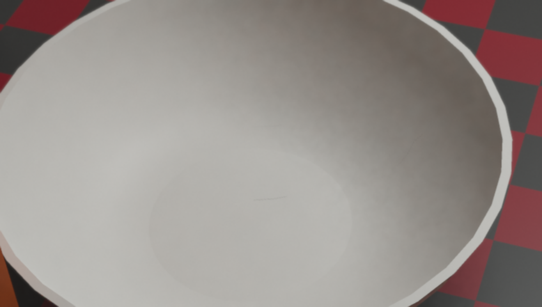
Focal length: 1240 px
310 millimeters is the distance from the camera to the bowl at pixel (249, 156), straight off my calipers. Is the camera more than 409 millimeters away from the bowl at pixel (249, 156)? nope
